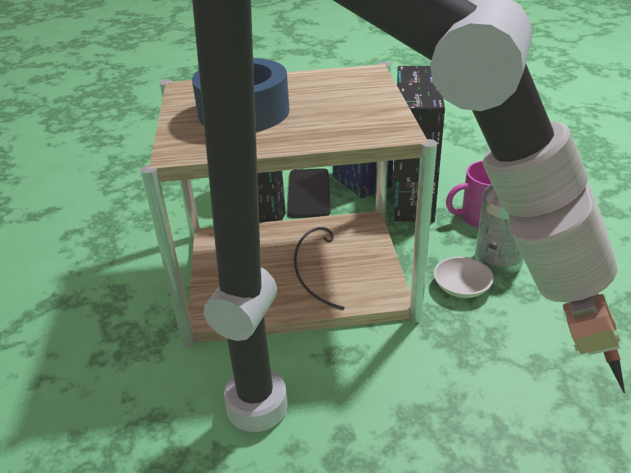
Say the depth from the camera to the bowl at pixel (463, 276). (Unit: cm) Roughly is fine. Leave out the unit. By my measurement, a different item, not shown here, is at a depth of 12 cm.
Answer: 89
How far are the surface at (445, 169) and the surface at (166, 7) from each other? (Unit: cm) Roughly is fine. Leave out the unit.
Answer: 132
